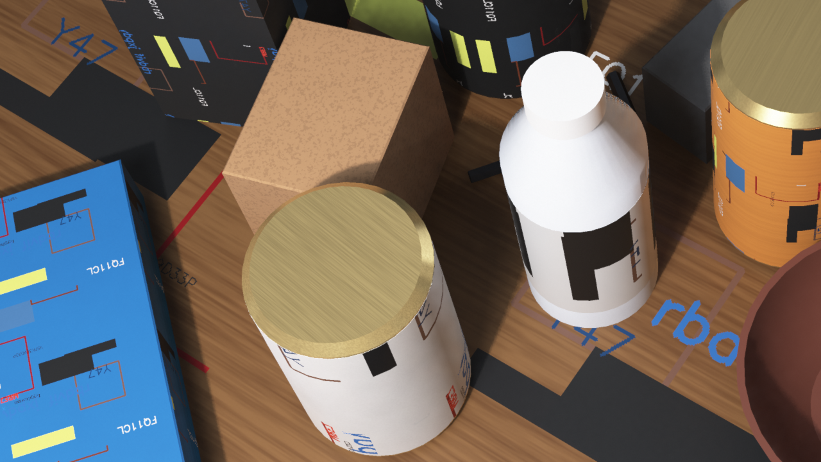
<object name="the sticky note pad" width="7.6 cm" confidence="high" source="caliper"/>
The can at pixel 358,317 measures 7.2 cm across.
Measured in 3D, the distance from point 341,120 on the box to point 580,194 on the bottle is 12.2 cm.
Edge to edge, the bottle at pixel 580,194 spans 5.5 cm.
